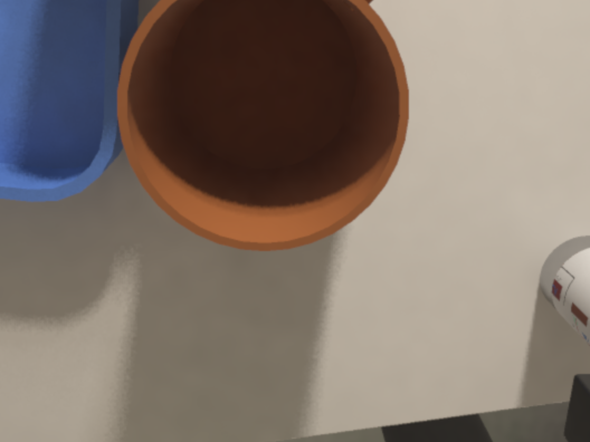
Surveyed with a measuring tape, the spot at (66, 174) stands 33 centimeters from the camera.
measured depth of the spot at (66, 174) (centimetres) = 33
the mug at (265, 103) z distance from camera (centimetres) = 34
